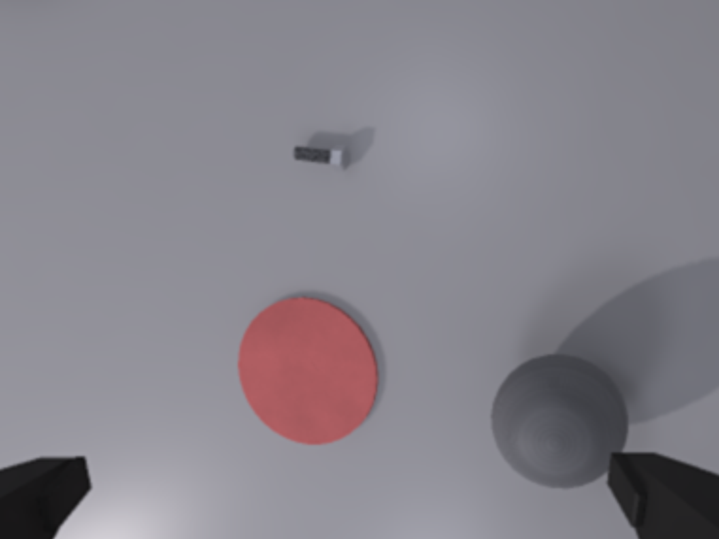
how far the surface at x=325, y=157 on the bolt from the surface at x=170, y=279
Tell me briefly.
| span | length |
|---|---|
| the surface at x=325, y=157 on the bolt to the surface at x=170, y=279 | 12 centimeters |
It comes to 12 centimeters.
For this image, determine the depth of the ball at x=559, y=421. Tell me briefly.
Depth: 23 centimeters.
